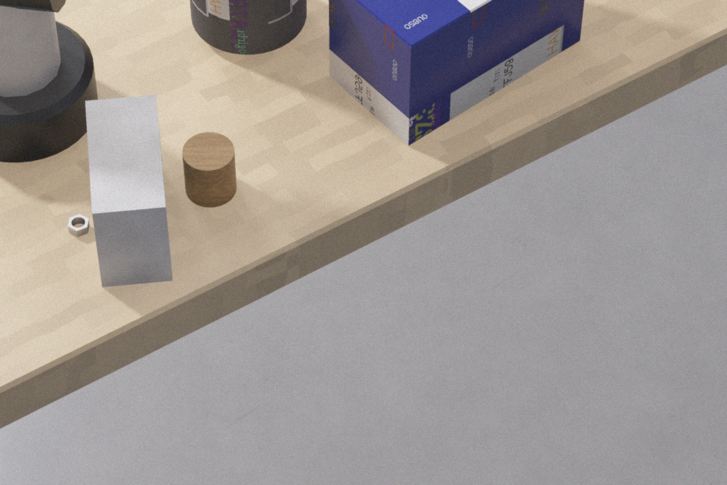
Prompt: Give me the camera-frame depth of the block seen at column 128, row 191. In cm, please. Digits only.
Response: 107.7

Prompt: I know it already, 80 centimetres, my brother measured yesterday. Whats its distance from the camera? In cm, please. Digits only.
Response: 80

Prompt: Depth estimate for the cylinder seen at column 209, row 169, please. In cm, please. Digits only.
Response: 83.4

